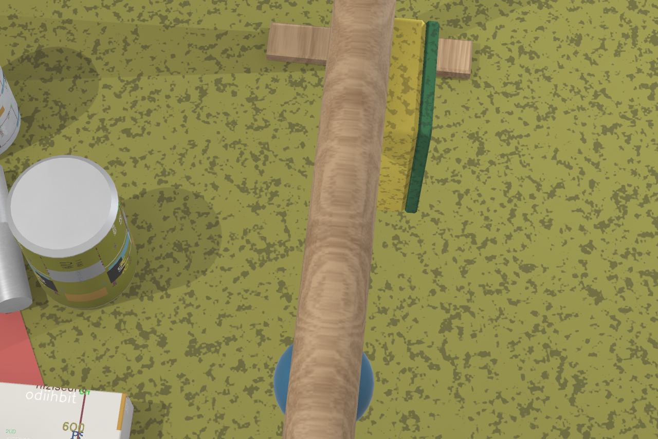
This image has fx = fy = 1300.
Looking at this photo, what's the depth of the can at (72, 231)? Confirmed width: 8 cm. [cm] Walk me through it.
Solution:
Real size = 8.0 cm (from the question)
Edges: (21, 249), (124, 215)
Size in pixels = sqrt((124 - 21)^2 + (249 - 215)^2) = 108 px
Distance = focal length * real size / size in pixels = 1300 * 8.0 / 108 = 96.3 cm
